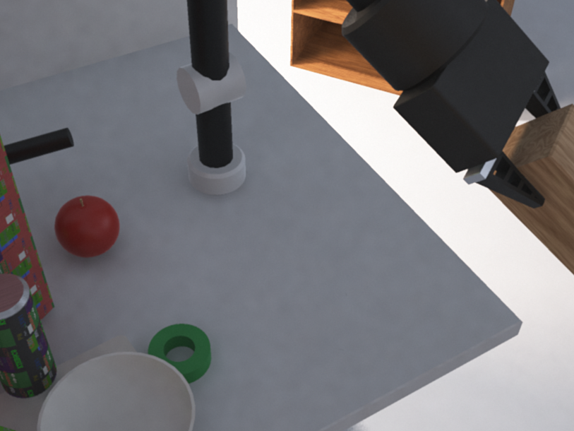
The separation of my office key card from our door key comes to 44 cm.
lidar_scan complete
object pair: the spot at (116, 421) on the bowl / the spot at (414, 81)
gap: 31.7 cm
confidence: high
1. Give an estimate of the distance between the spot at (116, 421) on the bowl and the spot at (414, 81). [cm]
31.7 cm
